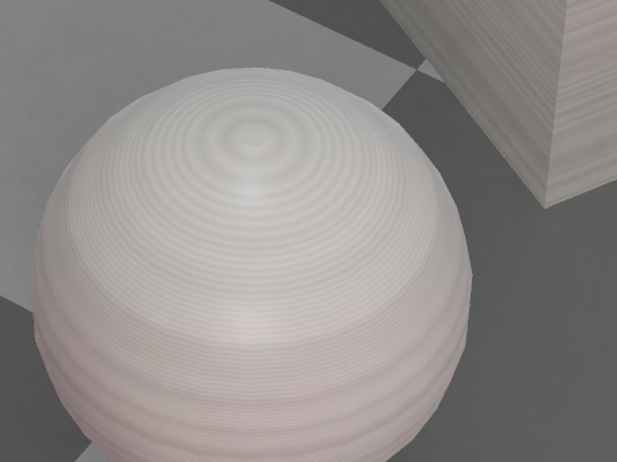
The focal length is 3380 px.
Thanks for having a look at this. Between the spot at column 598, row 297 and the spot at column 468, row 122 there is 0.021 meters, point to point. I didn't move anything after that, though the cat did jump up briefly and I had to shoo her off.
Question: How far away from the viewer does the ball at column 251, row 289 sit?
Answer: 0.228 meters from the camera.

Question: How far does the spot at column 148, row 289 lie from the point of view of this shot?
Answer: Depth: 0.229 meters.

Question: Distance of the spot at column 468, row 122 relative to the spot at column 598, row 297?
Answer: It comes to 0.021 meters.

